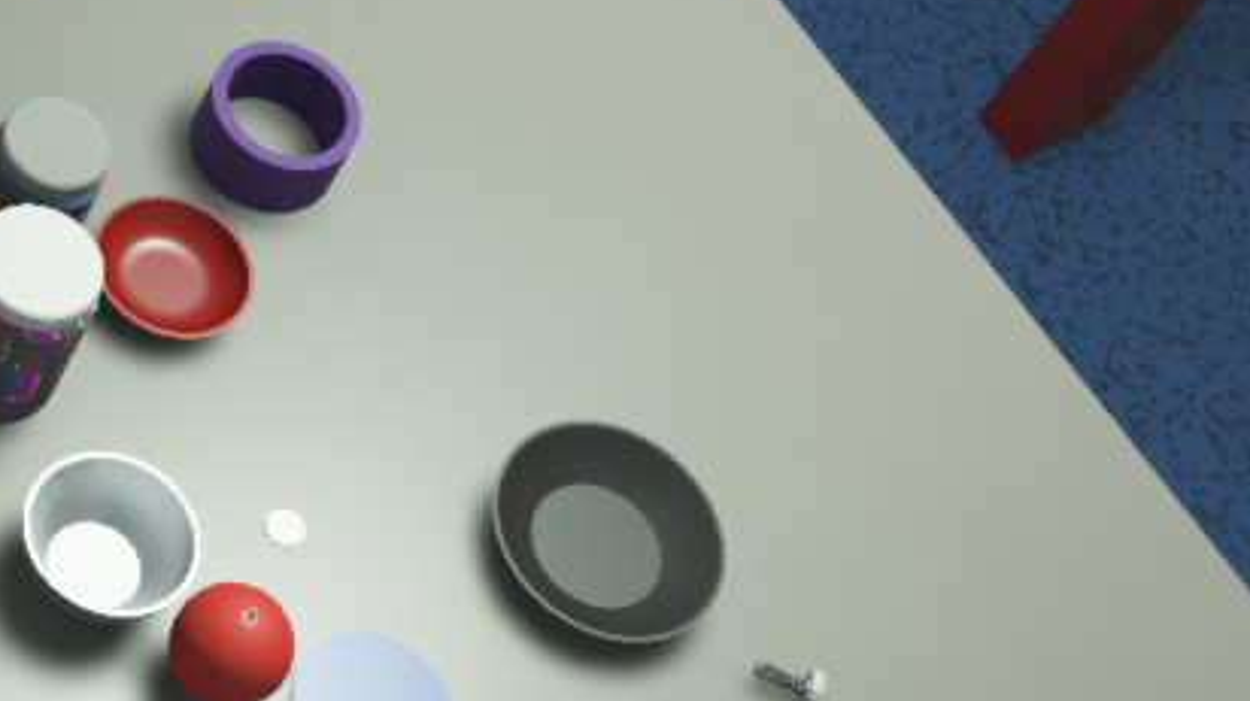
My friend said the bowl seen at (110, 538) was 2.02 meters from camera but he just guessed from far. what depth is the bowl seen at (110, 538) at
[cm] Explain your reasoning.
Physical size ≈ 9.8 cm
Opposite edges: (44, 474), (171, 600)
Size in the image = sqrt((171 - 44)^2 + (600 - 474)^2) = 179 px
Focal length ≈ 3540 px
Distance from the camera = focal length * physical size / size in the image = 3540 * 9.8 / 179 = 193.8 cm
